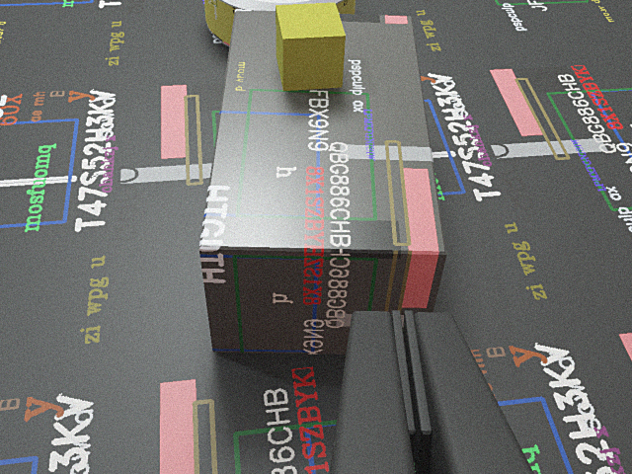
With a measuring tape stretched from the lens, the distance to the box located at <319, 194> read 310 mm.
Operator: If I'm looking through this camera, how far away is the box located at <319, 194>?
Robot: 310 mm
